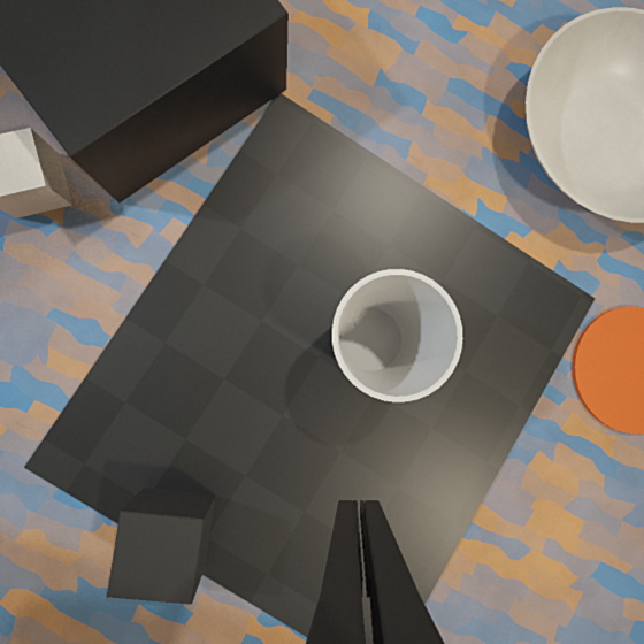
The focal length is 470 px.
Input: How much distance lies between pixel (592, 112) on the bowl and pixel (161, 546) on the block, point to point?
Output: around 447 millimeters
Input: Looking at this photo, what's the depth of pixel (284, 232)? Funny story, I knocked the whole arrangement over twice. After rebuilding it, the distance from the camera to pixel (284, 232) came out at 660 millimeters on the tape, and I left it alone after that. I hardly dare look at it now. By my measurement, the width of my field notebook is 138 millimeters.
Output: 660 millimeters
